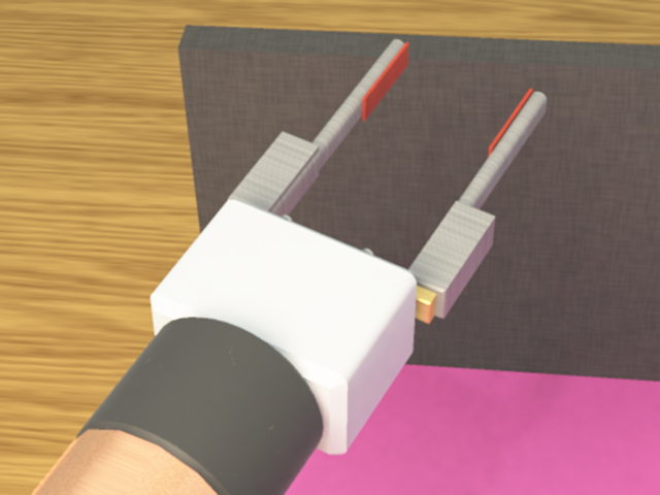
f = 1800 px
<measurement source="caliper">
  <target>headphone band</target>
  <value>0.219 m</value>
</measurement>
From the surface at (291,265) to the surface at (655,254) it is 0.321 m.
